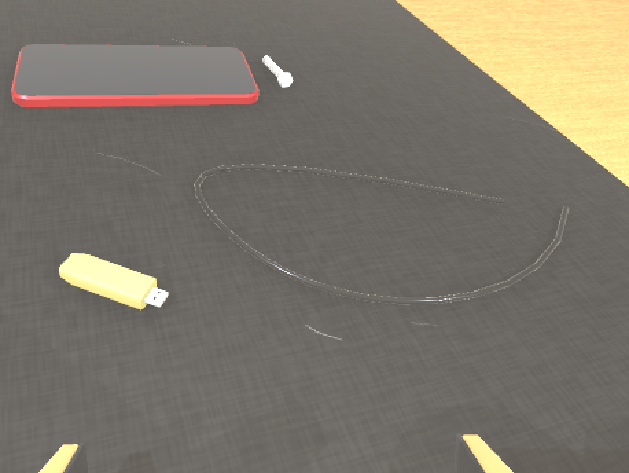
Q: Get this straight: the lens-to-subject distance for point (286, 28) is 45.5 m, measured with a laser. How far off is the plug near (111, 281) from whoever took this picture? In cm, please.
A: 21.1cm.
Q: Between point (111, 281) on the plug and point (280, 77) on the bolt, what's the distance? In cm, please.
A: 21.4cm.
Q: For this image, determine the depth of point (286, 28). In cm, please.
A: It looks closer to 45.5cm, so I'd double-check that 45.5 m.
